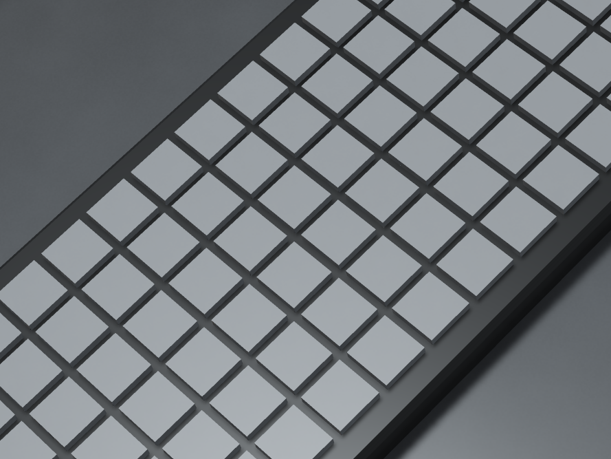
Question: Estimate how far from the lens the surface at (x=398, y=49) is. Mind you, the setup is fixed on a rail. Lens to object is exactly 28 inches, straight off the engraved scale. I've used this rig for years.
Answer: Using the given value, 28 inches.

